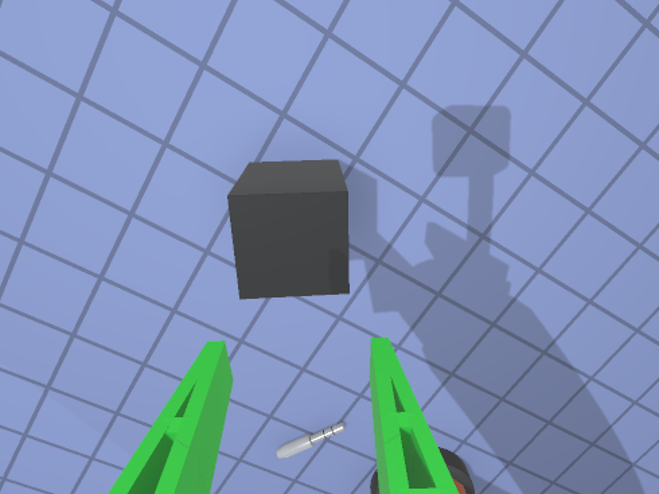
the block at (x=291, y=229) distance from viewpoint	0.204 m.
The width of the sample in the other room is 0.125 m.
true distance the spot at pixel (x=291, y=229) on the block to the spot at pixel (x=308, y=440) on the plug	0.222 m.
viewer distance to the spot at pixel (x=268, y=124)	0.258 m.
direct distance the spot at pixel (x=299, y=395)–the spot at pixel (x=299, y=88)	0.234 m.
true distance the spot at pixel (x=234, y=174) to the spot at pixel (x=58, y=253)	0.132 m.
